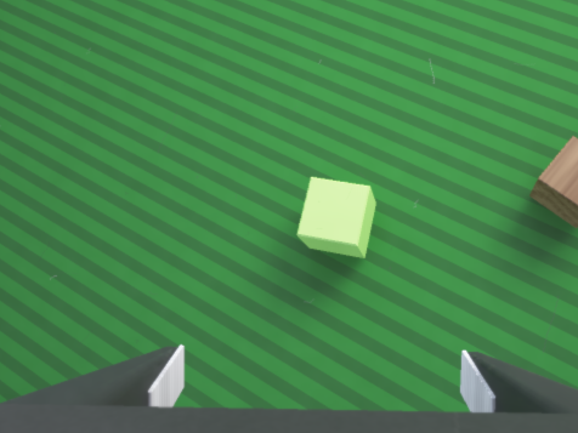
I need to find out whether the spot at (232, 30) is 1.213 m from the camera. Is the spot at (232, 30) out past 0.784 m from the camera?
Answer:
no
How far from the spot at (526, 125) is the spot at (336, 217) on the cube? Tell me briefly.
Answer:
They're about 0.172 m apart.
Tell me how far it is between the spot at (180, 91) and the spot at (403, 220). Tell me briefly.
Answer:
Somewhere around 0.237 m.
